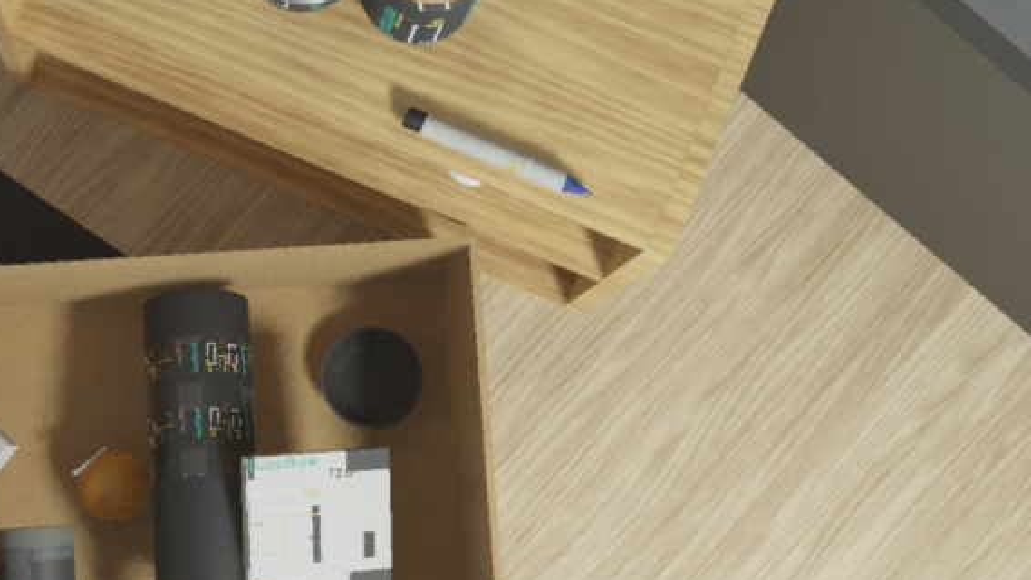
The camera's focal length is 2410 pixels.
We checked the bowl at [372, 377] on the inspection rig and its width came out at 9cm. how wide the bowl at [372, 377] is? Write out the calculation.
True size = 9.0 cm (your figure)
No estimate is needed, so the answer is 9.0 cm.
